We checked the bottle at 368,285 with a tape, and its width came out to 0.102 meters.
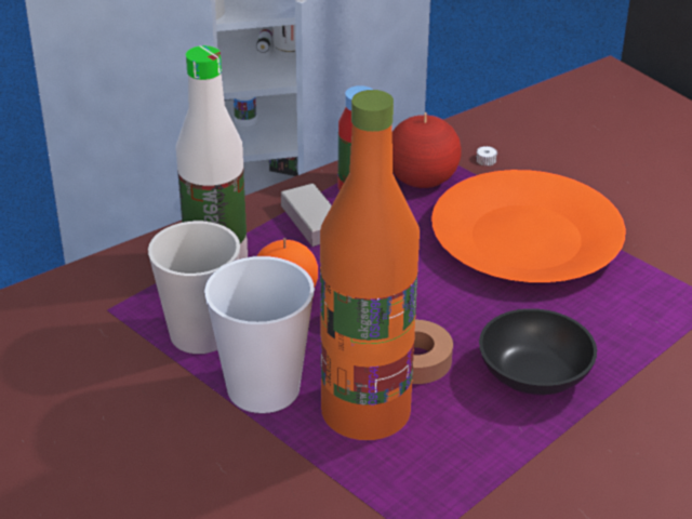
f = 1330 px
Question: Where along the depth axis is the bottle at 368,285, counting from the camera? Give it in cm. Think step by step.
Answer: Actual size ≈ 10.2 cm, as given
Opposite edges: (320, 264), (417, 264)
Size in the image = 417 - 320 = 97 px
Distance = focal length · actual size / size in the image = 1330 · 10.2 / 97 = 139.9 cm
